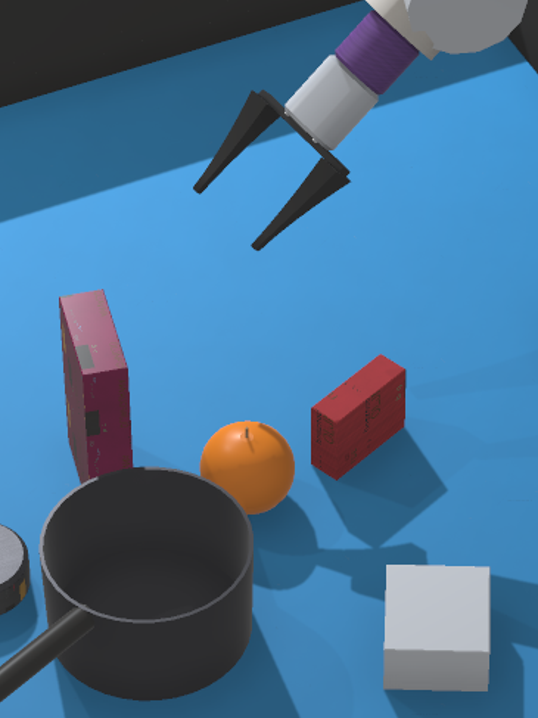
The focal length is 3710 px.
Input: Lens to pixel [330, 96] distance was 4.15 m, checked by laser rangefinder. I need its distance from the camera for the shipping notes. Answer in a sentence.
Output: The camera is separated from pixel [330, 96] by 4.15 m.
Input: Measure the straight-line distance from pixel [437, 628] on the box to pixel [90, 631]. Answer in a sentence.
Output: The distance from pixel [437, 628] on the box to pixel [90, 631] is 0.37 m.
